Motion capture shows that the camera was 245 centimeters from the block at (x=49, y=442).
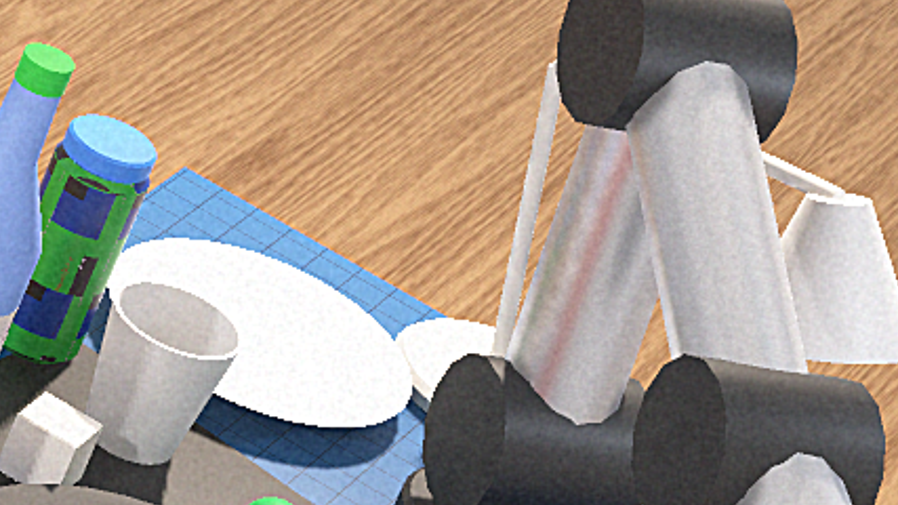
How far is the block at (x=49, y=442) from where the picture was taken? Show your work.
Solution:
Distance from the camera ≈ 245.0 cm (your figure)
So the depth is 245.0 cm.
